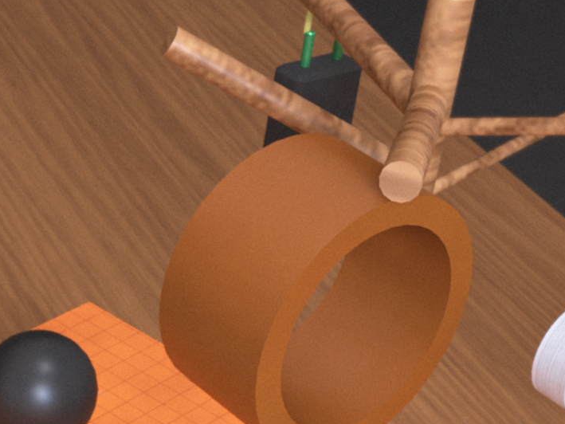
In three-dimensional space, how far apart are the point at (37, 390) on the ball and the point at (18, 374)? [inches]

roughly 0.5 inches

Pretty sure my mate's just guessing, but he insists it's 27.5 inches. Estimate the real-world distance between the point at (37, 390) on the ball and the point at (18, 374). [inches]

roughly 0.5 inches

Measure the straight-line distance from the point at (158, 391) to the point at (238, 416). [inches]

roughly 12.4 inches

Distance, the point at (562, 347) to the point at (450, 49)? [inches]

roughly 8 inches

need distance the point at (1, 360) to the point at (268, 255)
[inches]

roughly 11.3 inches

